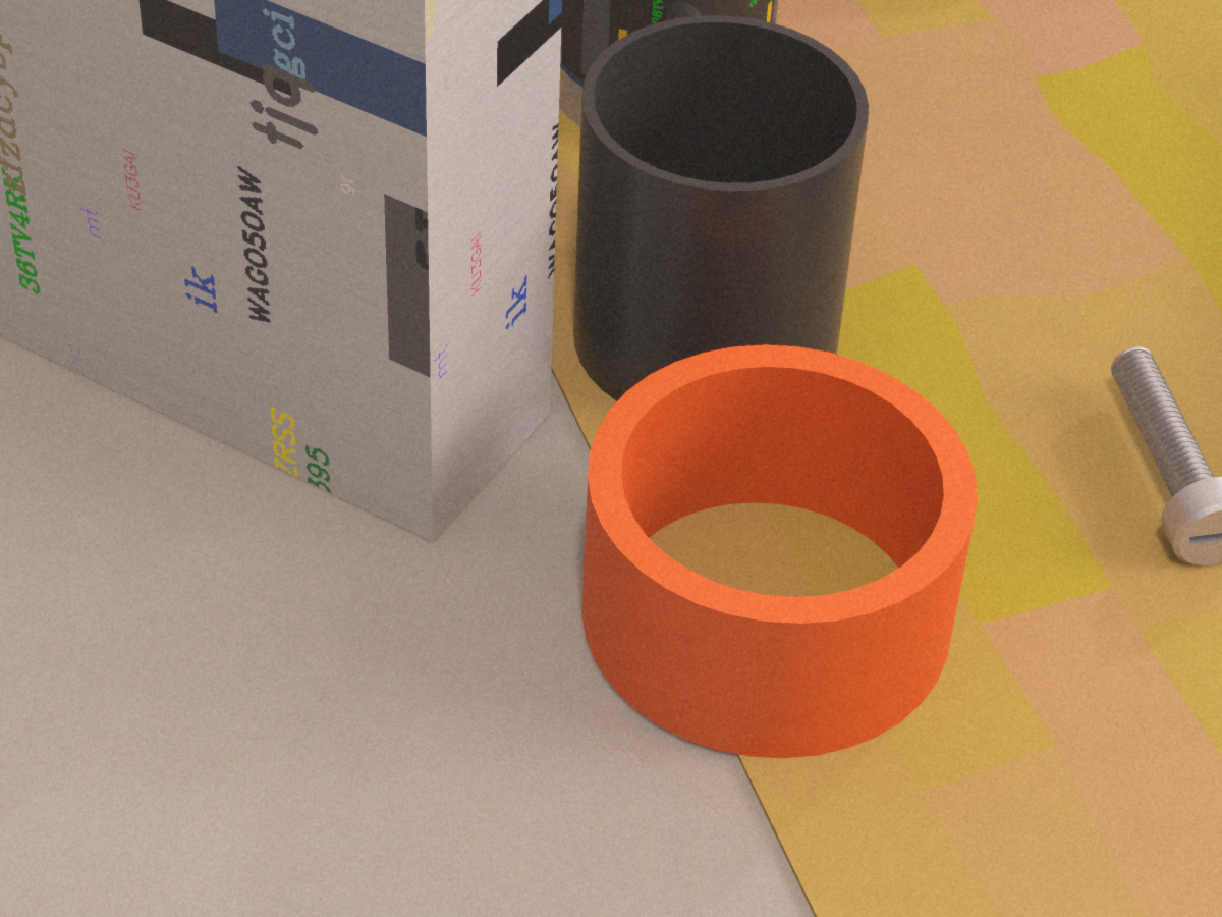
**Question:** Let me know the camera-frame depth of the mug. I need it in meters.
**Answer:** 0.648m.

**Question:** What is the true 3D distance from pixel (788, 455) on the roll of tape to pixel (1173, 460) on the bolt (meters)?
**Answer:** 0.1m.

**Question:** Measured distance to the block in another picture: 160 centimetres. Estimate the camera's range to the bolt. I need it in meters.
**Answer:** 0.671m.

